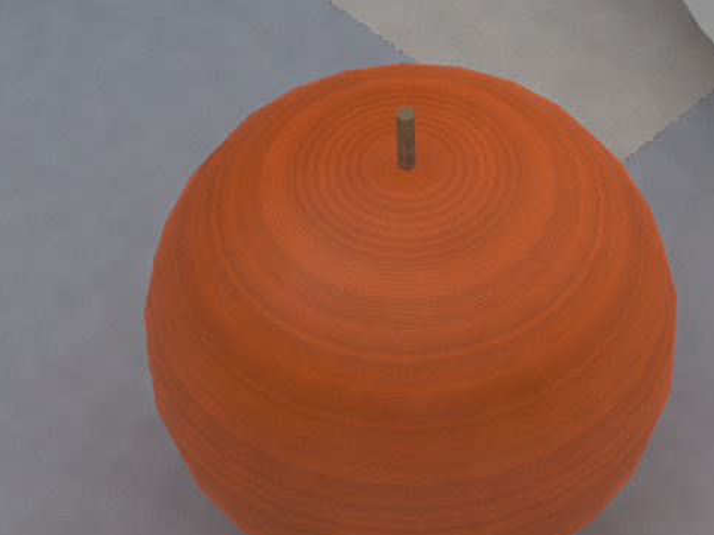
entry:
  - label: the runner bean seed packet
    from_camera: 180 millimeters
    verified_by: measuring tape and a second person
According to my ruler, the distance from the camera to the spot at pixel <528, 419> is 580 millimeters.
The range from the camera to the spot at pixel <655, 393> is 595 millimeters.
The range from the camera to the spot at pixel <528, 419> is 580 millimeters.
